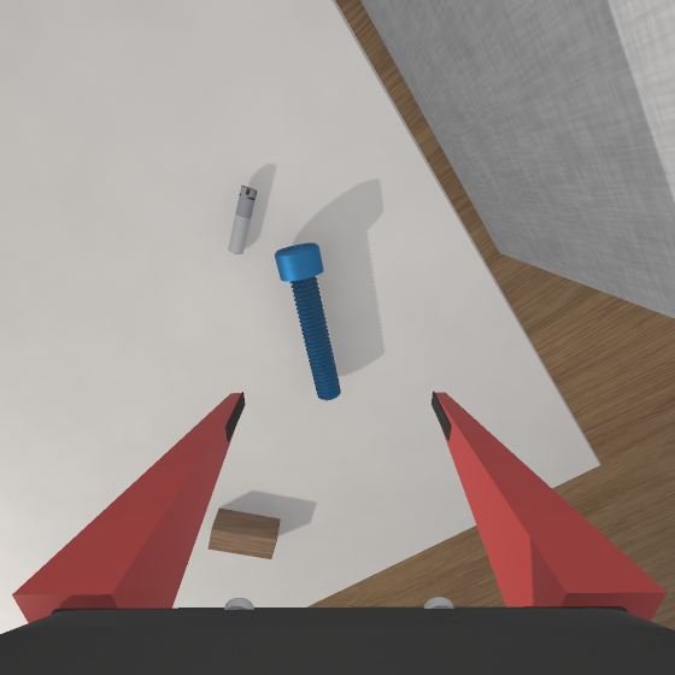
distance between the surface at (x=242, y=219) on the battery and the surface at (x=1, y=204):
166 millimetres
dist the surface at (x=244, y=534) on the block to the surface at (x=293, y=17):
402 millimetres
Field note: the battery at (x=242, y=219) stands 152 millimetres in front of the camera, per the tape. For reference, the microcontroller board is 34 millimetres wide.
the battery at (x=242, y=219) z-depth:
152 millimetres
